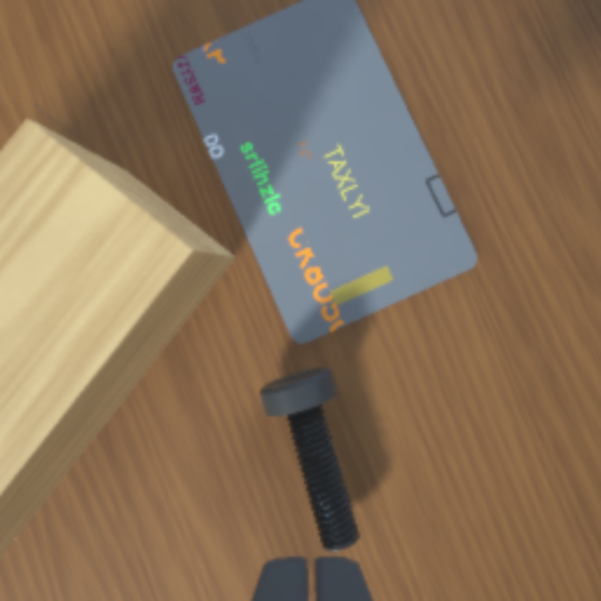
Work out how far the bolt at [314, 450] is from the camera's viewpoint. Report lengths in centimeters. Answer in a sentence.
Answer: The bolt at [314, 450] is at a depth of 16.6 centimeters.
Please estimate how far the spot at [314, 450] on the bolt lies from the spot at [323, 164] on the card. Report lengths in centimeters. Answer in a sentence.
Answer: Going straight from the spot at [314, 450] on the bolt to the spot at [323, 164] on the card covers 7.3 centimeters.
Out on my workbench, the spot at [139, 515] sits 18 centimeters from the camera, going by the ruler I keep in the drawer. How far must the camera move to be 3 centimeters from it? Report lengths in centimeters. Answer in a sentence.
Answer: Going by the figure you gave, it's 15 centimeters.
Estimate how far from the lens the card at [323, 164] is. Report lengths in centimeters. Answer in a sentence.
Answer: Relative to the camera, the card at [323, 164] sits at a depth of 17.4 centimeters.
